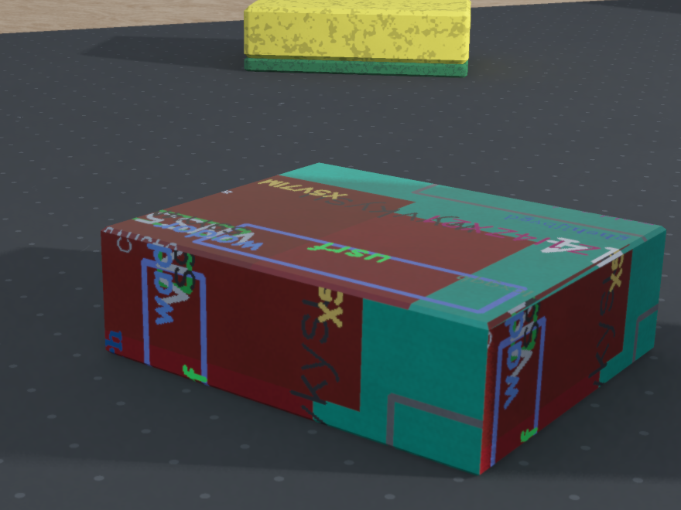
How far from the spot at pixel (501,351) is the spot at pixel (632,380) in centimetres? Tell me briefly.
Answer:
5.3 centimeters or so.
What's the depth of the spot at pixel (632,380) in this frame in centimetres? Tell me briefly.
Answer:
23.8 centimeters from the camera.
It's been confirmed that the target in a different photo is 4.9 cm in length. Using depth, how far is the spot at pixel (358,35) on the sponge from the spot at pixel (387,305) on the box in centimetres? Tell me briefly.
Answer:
Looks like 37.5 centimeters.
